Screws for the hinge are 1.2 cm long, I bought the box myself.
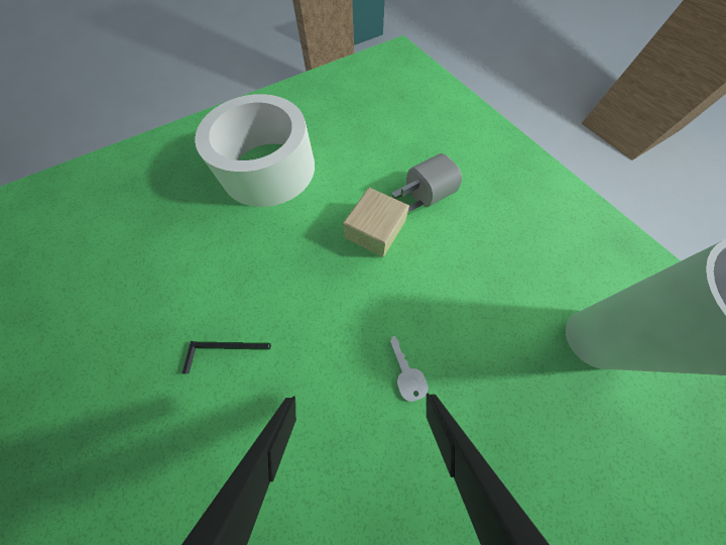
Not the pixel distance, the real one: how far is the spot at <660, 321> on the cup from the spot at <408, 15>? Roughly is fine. ~224 cm
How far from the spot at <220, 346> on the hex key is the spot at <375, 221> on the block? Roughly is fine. ~16 cm
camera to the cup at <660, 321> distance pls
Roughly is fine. ~14 cm
